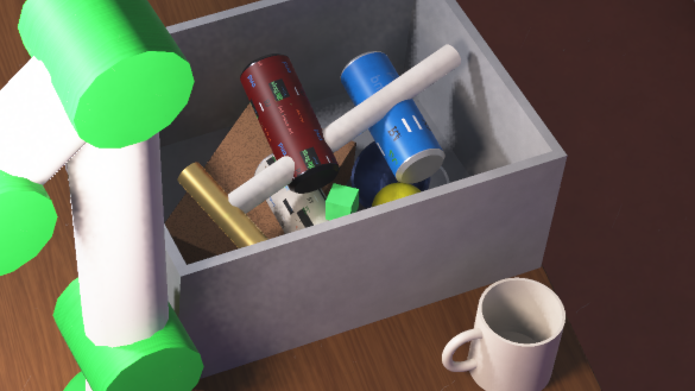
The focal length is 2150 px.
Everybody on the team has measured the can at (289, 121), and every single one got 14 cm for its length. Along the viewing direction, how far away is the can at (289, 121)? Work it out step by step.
True size = 14.0 cm (from the question)
Edges: (259, 57), (319, 188)
Size in the image = √((319 - 259)² + (188 - 57)²) = 144 px
Depth = focal length × true size / size in the image = 2150 × 14.0 / 144 = 209.0 cm
